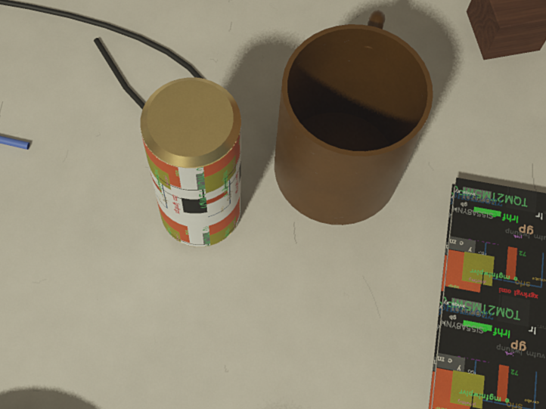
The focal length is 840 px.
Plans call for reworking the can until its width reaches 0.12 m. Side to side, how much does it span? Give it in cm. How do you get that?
Depth ≈ 45.3 cm
Edges: (148, 162), (240, 162)
Size in the image = 240 - 148 = 92 px
True size = depth · size in the image / focal length = 45.3 · 92 / 840 = 5.0 cm
